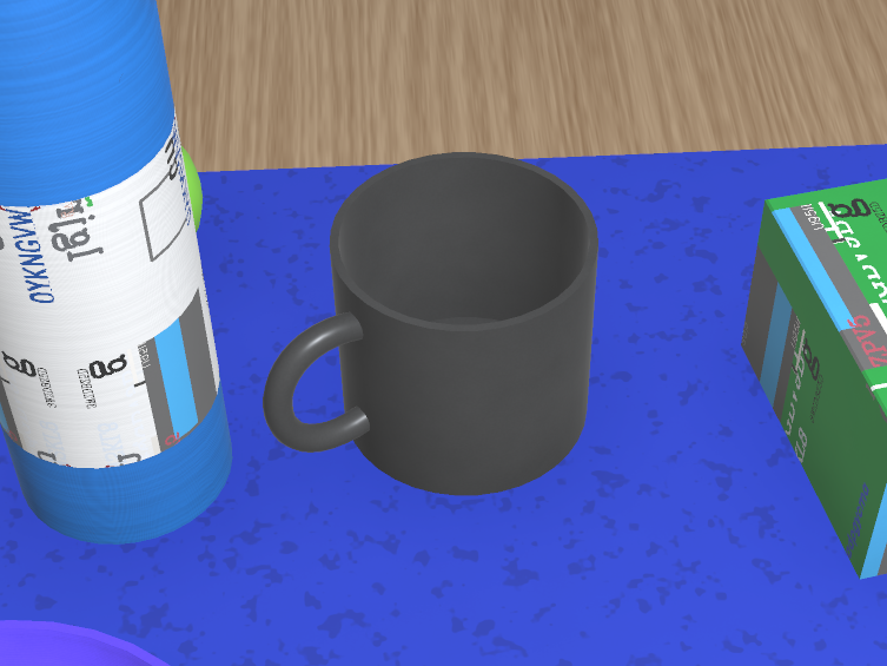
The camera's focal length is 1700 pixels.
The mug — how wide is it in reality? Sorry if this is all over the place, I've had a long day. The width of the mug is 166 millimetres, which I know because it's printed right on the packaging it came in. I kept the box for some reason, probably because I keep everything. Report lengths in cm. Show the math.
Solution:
Physical span: about 16.6 cm (your figure)
So the width is 16.6 cm.
